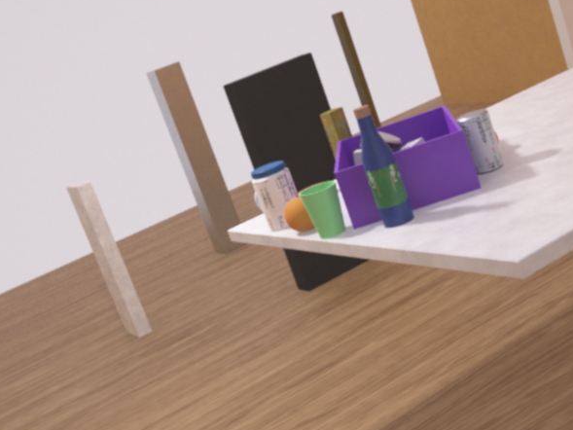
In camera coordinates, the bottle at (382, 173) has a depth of 1.69 m.
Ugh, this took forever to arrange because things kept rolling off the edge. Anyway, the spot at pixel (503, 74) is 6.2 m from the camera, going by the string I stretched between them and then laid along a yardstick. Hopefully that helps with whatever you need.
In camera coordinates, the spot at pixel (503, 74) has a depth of 6.2 m.
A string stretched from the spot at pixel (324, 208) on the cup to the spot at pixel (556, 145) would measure 0.51 m.
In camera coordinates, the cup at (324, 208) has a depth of 1.79 m.
